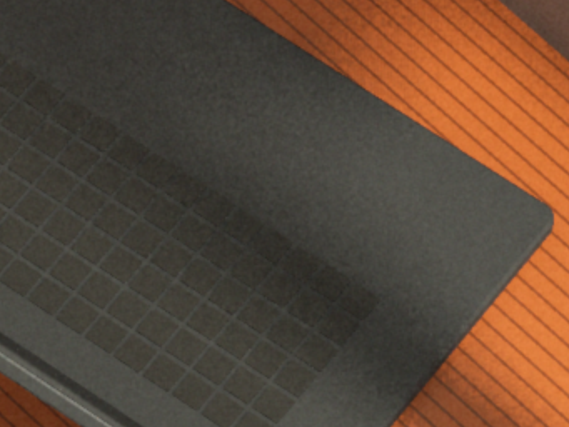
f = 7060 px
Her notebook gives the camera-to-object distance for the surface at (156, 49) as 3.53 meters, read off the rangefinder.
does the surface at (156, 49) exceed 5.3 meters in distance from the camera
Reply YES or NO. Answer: NO
